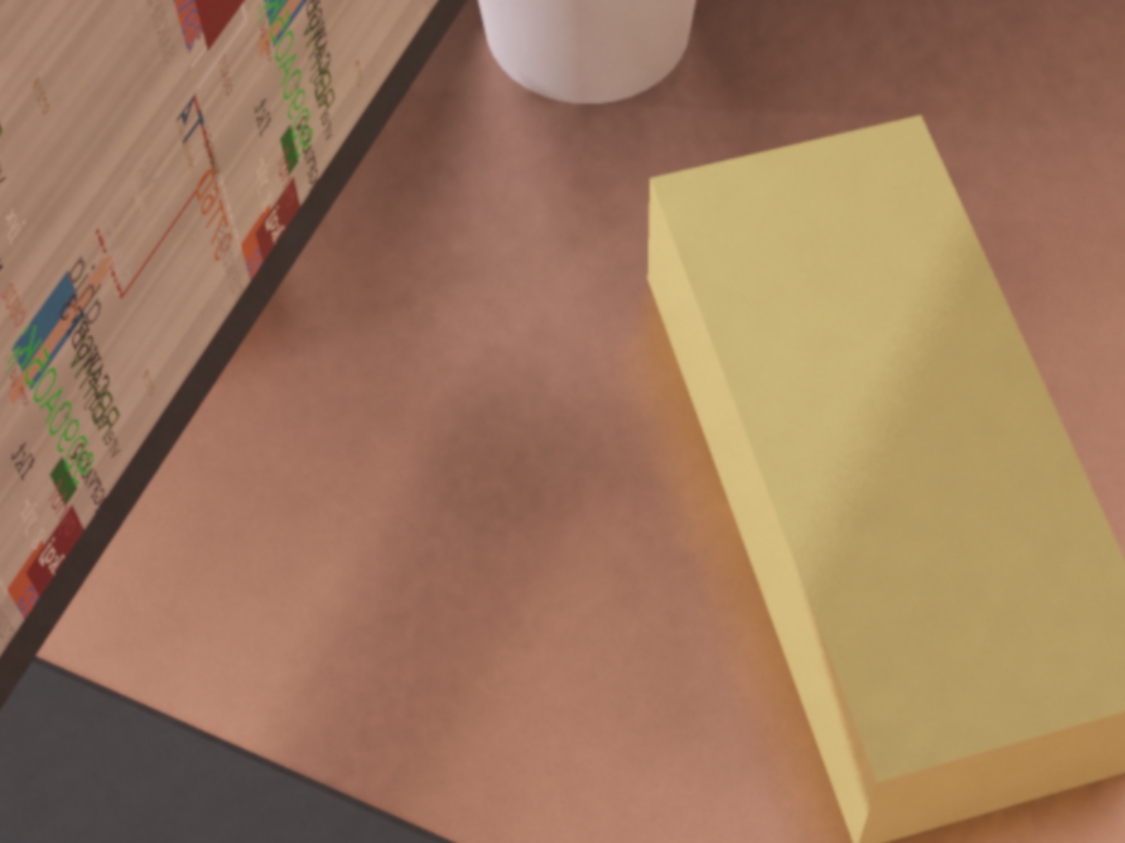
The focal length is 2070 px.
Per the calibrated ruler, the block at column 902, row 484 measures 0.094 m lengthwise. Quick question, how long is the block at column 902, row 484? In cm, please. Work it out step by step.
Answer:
True span ~ 9.4 cm (as stated)
Answer: 9.4 cm
